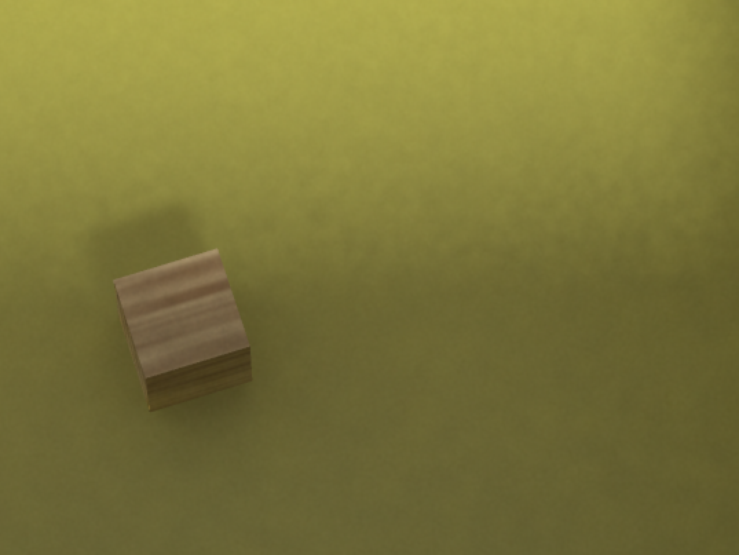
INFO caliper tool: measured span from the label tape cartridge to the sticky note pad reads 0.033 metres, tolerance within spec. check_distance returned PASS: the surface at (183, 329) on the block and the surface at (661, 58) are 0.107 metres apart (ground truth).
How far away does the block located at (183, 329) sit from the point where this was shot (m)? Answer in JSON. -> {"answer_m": 0.915}
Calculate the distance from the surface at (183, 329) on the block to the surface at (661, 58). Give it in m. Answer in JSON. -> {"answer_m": 0.107}
